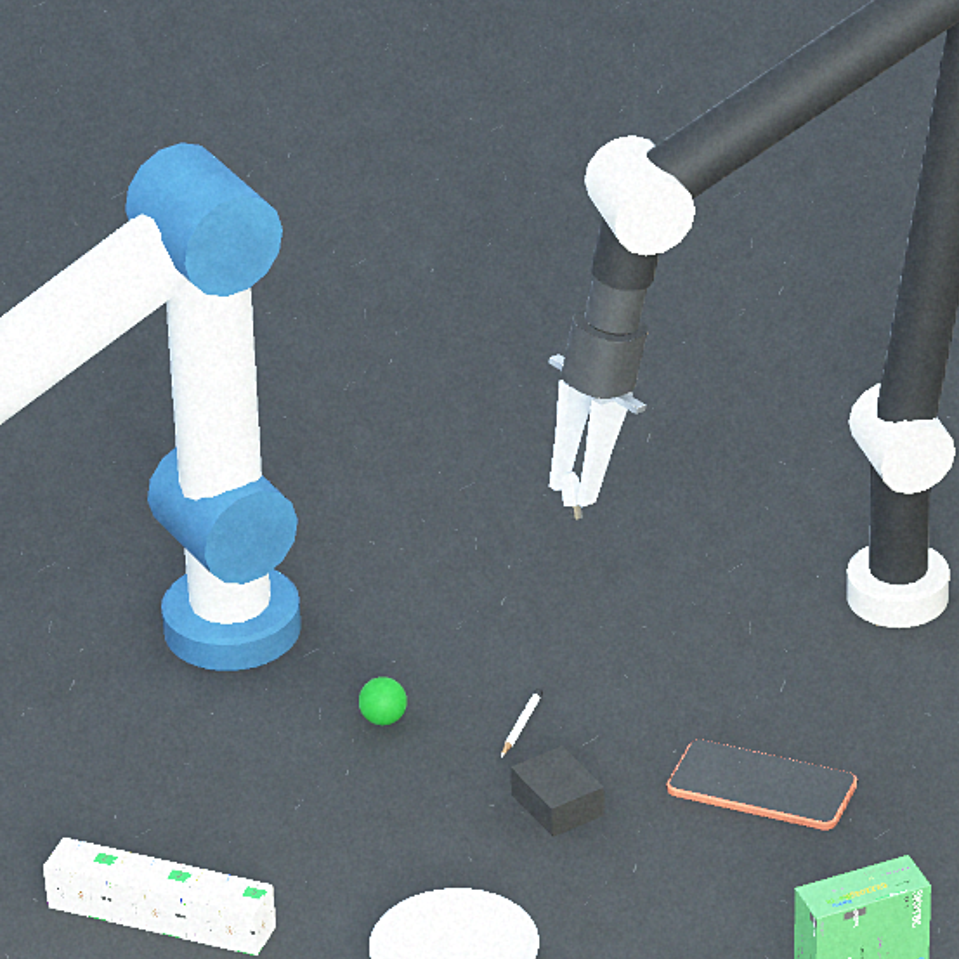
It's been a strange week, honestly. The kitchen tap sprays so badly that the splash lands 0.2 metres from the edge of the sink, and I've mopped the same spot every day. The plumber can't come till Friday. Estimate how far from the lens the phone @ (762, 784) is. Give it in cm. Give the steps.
Actual span: about 14.5 cm
Endpoints: (677, 765), (846, 803)
Span in the image = sqrt((846 - 677)^2 + (803 - 765)^2) = 173 px
Focal length: about 4800 px
Depth = focal length * actual span / span in the image = 4800 * 14.5 / 173 = 402.3 cm
